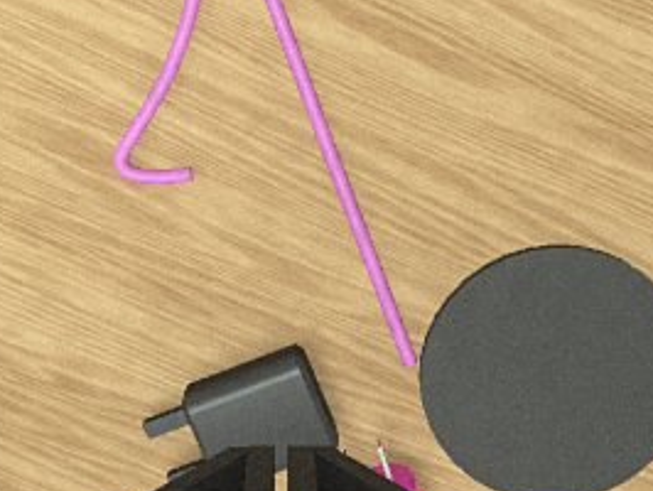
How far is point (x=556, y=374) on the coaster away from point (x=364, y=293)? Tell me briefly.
About 3 inches, straight-line.
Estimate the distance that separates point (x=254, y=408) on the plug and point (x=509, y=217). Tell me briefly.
Looks like 4.5 inches.
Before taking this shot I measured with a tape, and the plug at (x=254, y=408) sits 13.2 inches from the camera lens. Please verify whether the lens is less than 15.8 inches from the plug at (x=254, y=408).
yes
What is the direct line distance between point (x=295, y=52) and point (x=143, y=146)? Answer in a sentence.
It comes to 2.4 inches.
